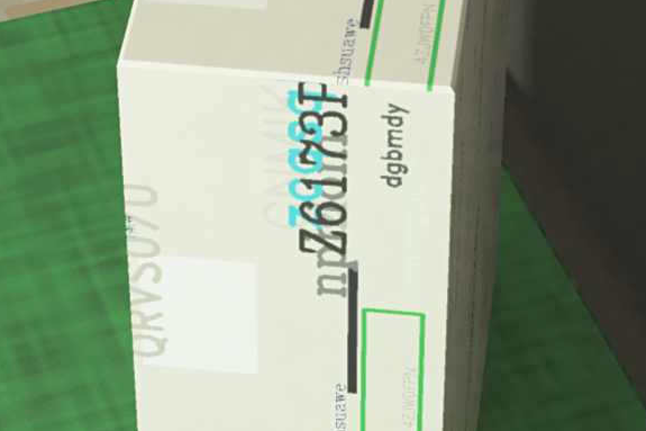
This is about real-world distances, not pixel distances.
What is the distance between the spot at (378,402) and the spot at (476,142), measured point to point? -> Around 7cm, point to point.
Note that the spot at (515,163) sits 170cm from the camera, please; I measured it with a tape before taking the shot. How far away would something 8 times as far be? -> That comes to 1360cm.
